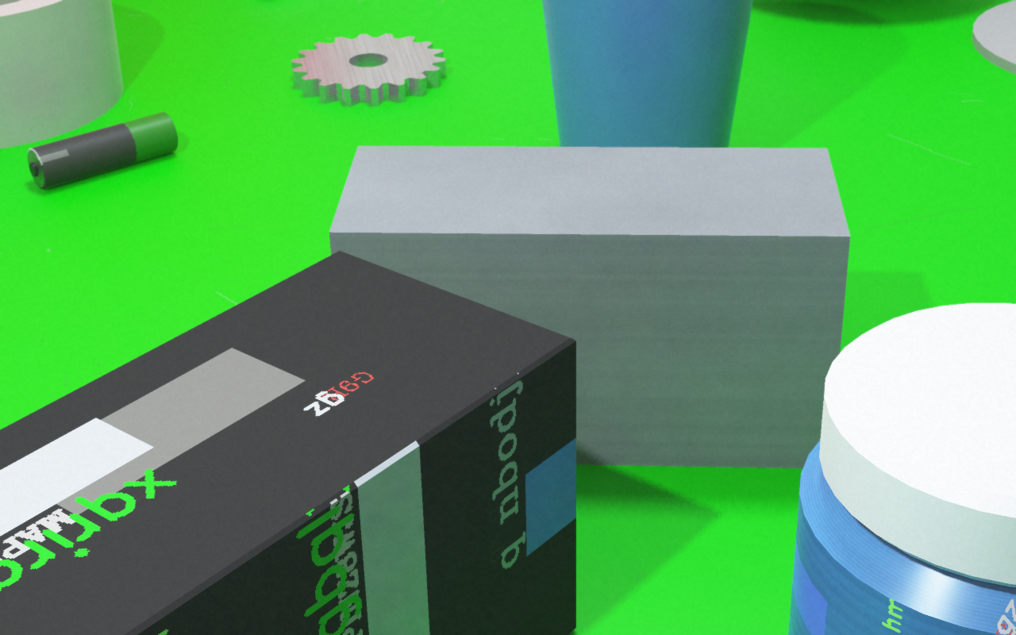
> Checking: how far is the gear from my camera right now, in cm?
That's 64 centimeters.
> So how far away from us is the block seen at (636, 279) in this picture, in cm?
It's 40 centimeters away.
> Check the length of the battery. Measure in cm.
Roughly 5 centimeters at its longest.
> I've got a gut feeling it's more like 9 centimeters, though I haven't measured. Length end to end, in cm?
That's around 5 centimeters.
